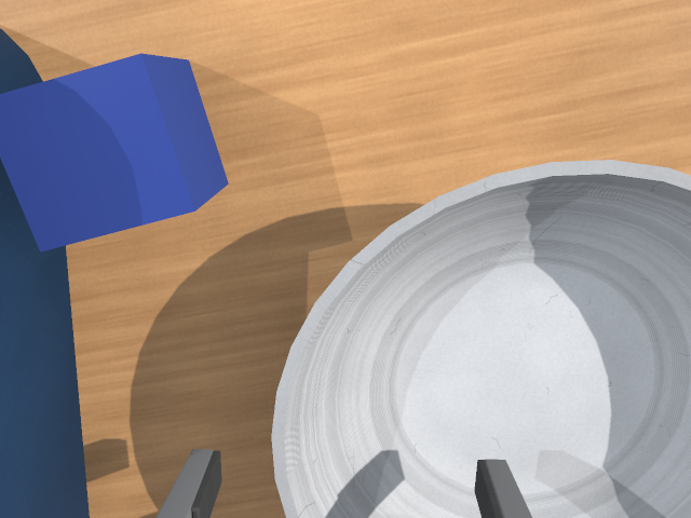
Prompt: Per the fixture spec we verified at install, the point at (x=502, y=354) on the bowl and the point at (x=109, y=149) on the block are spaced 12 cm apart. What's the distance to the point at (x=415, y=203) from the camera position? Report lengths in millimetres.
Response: 168 millimeters

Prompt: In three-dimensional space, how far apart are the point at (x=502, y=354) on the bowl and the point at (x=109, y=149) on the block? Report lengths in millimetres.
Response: 120 millimeters

